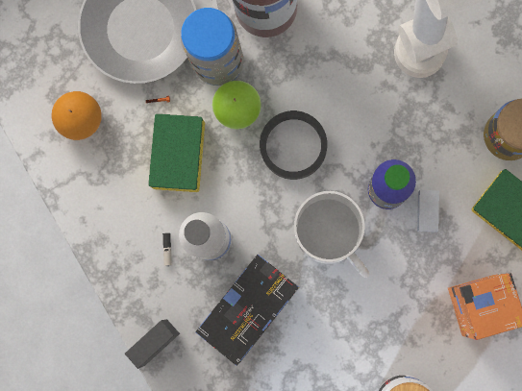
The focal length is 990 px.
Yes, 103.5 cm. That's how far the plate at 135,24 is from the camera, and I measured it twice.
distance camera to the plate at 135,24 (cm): 103.5
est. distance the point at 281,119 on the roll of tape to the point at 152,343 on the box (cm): 25.5
